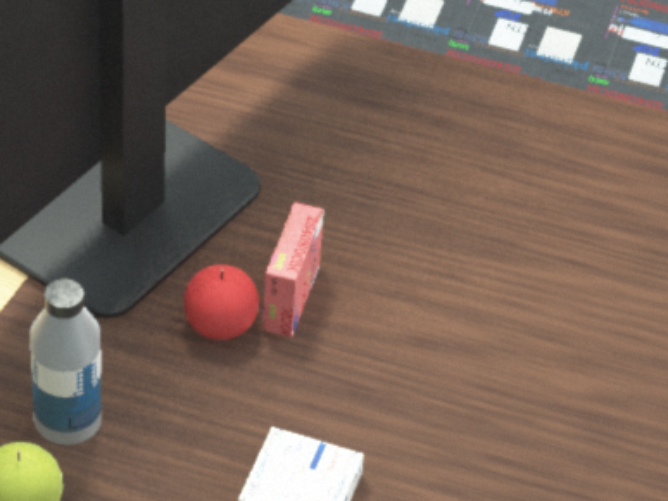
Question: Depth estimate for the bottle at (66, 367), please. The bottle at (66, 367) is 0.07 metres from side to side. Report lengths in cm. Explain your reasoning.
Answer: Actual size: about 7.0 cm (given)
Edge pixels: (31, 363), (100, 360)
Size in pixels = sqrt((100 - 31)^2 + (363 - 360)^2) = 69 px
Focal length: about 2630 px
Depth = focal length * actual size / size in pixels = 2630 * 7.0 / 69 = 266.8 cm
